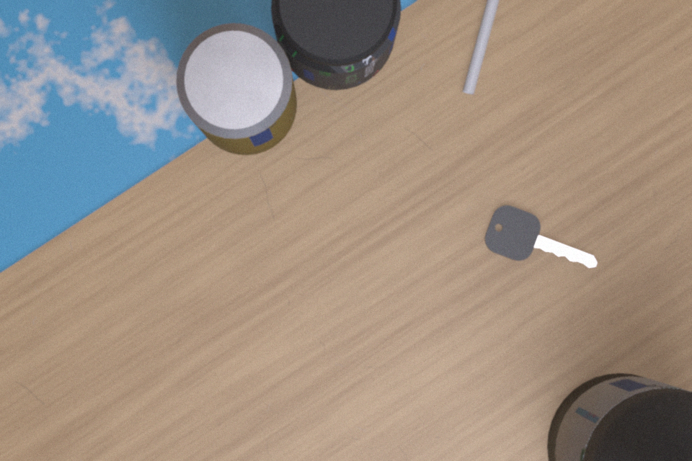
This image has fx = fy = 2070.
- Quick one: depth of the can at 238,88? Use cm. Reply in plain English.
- About 94.1 centimeters from the camera.
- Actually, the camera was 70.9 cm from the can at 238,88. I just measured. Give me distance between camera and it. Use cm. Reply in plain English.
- 70.9 centimeters.
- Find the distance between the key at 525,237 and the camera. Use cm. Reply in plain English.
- 80.7 centimeters from the camera.
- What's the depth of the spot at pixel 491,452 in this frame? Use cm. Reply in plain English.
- 80.7 centimeters.
